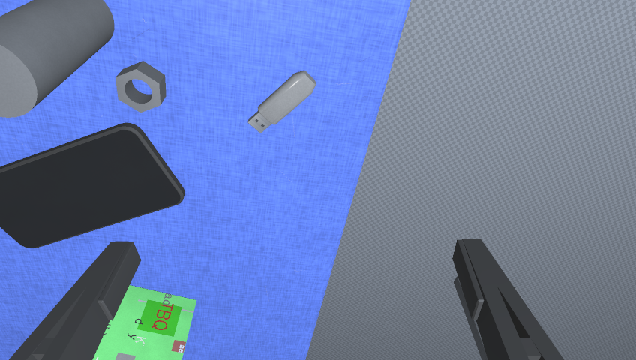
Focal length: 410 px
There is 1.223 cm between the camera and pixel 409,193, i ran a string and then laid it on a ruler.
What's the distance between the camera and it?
It looks closer to 1.223 m, so I'd double-check that 1.223 cm.
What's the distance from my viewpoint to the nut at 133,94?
About 0.261 m.
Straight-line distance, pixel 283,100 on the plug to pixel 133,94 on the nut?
About 0.095 m.
